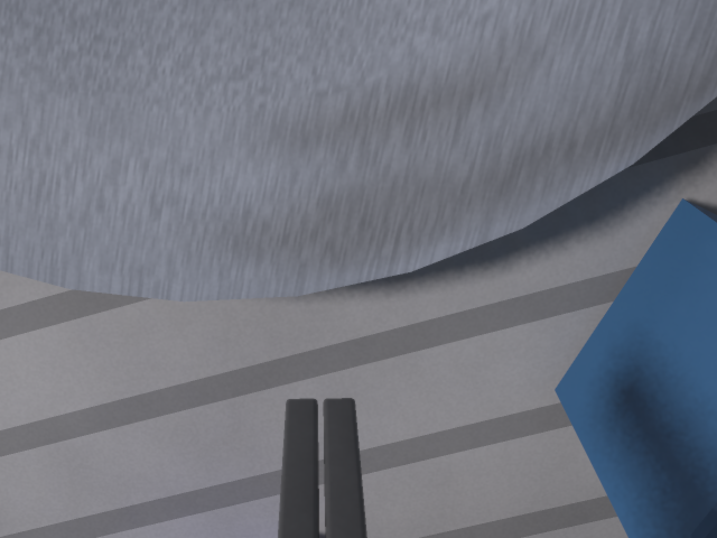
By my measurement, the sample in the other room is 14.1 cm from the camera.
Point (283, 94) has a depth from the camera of 13 cm.
